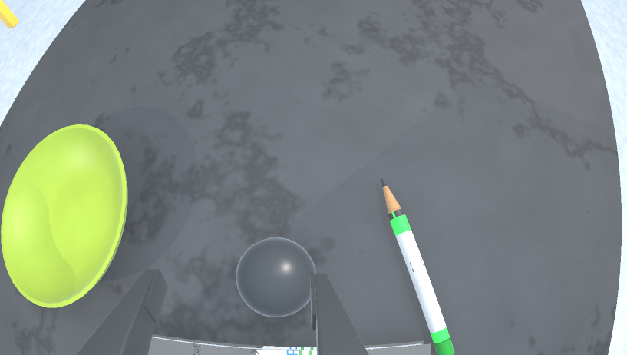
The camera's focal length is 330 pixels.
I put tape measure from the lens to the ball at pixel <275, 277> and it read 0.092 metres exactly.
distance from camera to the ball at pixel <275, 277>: 0.092 metres
